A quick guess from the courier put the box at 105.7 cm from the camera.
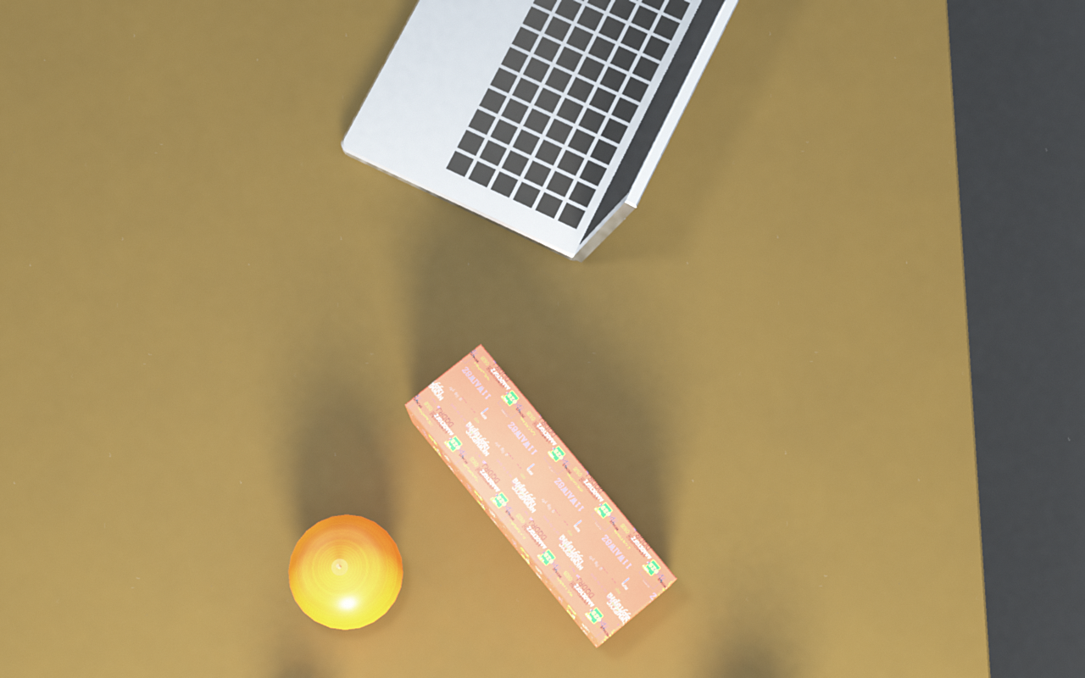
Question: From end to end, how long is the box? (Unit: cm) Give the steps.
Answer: Distance from the camera ≈ 112.7 cm
Opposite edges: (439, 377), (637, 613)
Span in the image = √((637 − 439)² + (613 − 377)²) = 308 px
Focal length ≈ 1620 px
True span = distance from the camera × span in the image / focal length = 112.7 × 308 / 1620 = 21.4 cm
